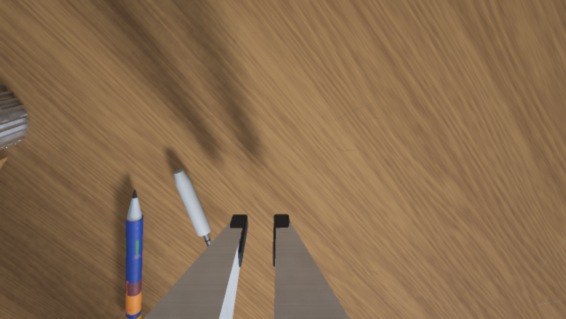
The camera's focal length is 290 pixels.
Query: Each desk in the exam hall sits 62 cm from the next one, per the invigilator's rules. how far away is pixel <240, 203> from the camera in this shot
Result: Roughly 17.2 cm
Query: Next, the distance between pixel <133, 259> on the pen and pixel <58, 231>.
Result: Roughly 5 cm
